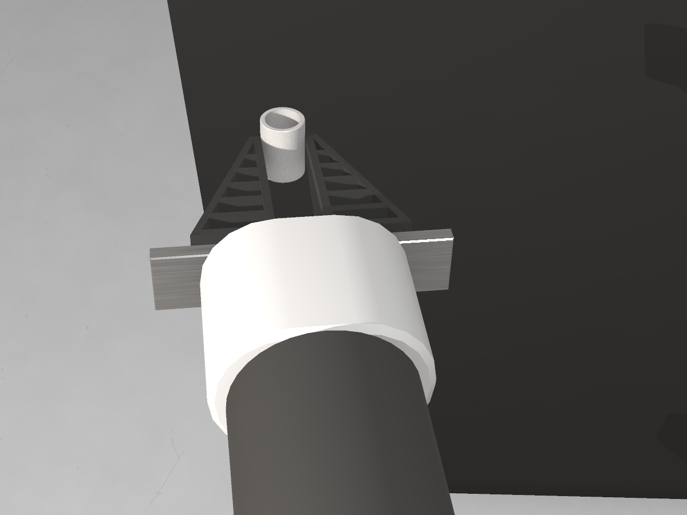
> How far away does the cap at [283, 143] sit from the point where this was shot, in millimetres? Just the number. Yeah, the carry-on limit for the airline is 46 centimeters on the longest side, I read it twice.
457
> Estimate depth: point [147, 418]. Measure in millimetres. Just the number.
1298
